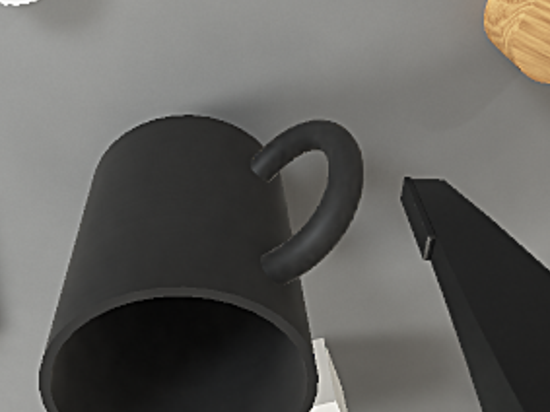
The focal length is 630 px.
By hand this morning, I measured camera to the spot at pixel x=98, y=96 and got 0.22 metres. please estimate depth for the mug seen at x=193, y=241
0.17 metres
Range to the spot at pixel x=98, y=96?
0.22 metres
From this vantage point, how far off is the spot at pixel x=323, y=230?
0.166 metres
